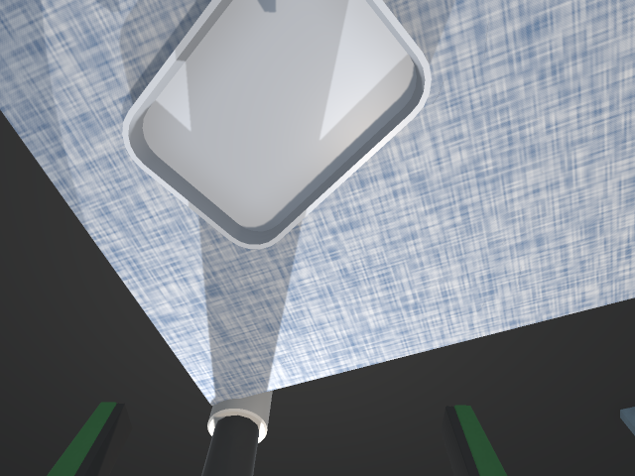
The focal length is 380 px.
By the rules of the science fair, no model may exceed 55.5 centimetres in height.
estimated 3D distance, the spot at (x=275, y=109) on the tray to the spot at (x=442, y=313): 32.6 centimetres
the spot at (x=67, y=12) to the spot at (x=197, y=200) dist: 19.9 centimetres
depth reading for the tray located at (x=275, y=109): 37.5 centimetres
